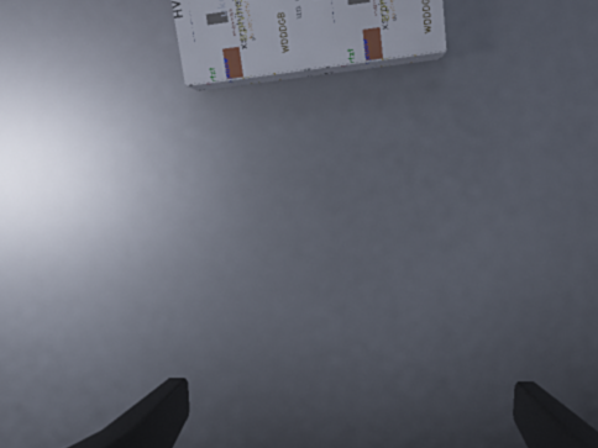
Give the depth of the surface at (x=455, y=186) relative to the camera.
36 cm.

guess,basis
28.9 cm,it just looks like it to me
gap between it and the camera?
36 cm.

